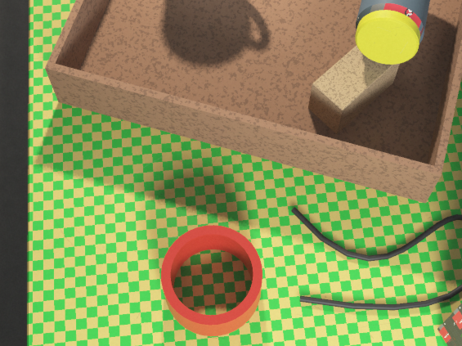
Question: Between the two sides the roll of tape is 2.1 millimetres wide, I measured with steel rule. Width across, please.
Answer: It looks closer to 92 millimetres, so I'd double-check that 2.1 millimetres.

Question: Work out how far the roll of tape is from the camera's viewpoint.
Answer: 843 millimetres

